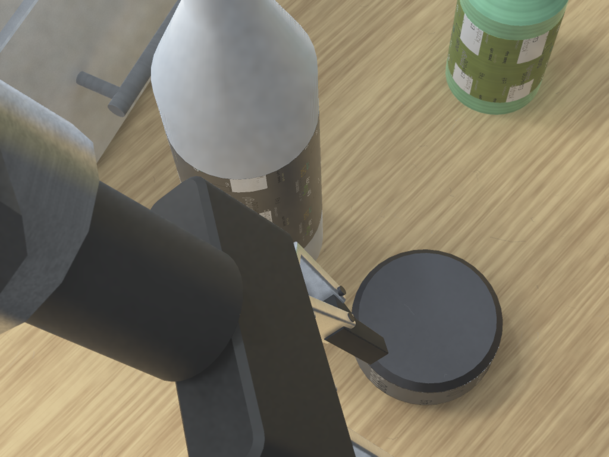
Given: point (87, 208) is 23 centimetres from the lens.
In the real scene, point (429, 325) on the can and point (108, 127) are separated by 19 centimetres, point to point.
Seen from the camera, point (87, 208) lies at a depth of 23 centimetres.
